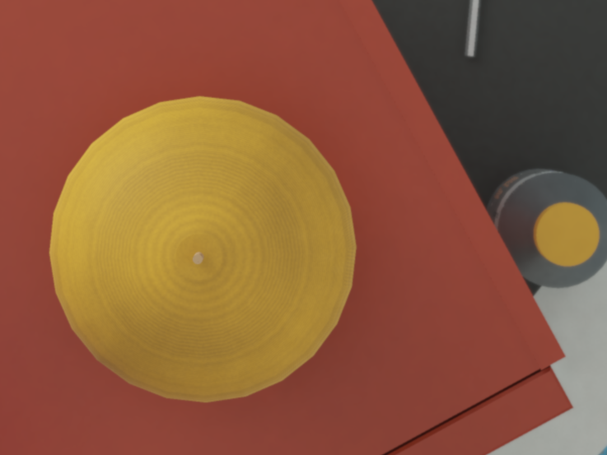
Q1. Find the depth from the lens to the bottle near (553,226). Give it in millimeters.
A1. 1198

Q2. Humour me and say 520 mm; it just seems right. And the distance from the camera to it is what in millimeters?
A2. 1198

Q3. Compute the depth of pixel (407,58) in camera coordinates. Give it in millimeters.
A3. 1331

